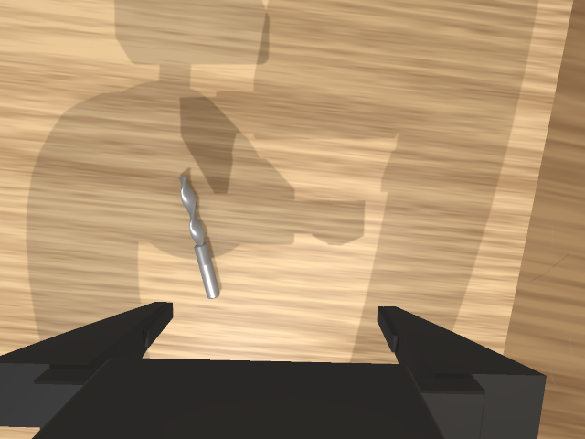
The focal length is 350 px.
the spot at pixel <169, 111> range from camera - 20.4 centimeters
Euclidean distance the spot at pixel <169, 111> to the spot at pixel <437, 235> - 17.7 centimeters
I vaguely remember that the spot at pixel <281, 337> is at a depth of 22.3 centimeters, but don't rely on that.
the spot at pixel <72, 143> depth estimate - 20.6 centimeters
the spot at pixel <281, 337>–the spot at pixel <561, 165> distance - 20.2 centimeters
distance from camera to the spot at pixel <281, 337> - 22.5 centimeters
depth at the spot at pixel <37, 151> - 20.7 centimeters
